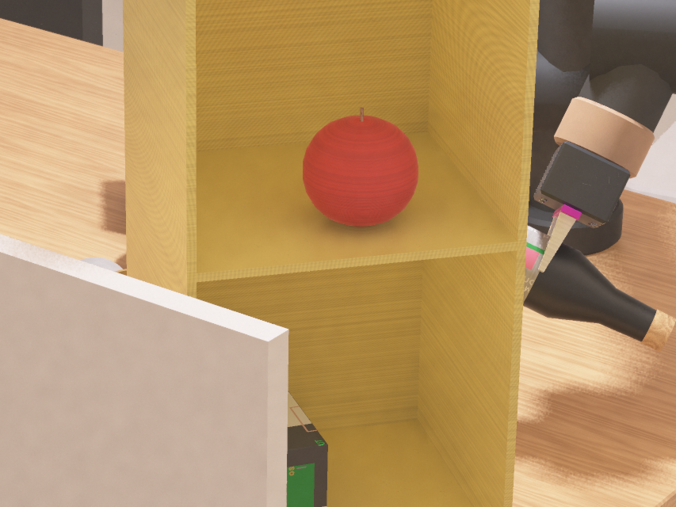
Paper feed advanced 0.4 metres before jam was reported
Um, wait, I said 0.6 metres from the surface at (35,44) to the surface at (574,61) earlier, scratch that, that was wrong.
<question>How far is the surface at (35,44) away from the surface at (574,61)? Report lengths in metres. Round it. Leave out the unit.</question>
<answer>0.8</answer>
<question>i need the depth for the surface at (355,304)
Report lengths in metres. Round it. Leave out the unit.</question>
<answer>2.1</answer>
